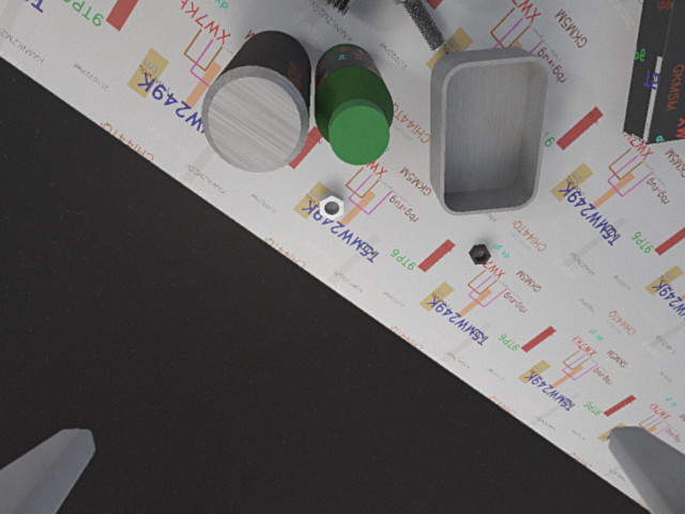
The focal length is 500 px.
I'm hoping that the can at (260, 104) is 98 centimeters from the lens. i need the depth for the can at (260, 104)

23.9 centimeters

